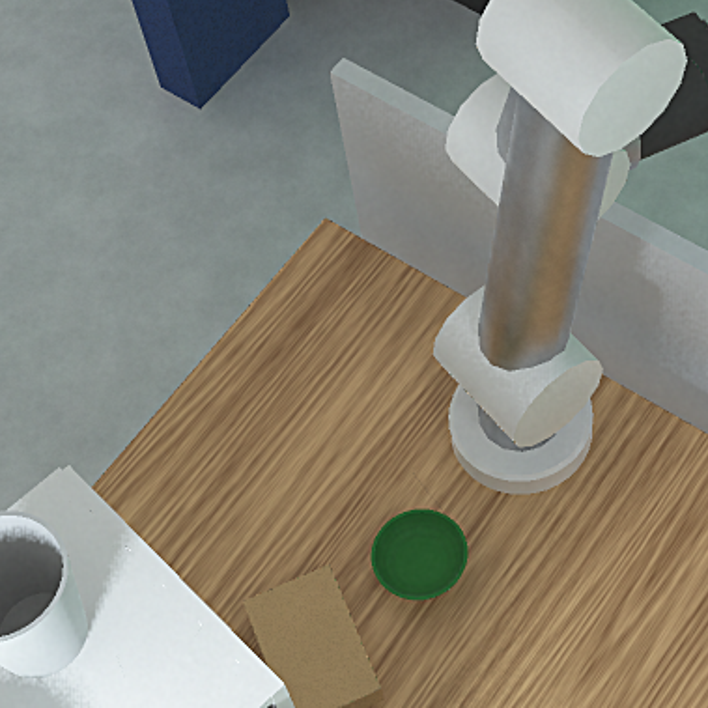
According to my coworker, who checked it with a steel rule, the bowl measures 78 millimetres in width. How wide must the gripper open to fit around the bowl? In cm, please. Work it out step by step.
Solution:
Physical size ≈ 7.8 cm (given)
There's nothing to calculate: the width is 7.8 cm.
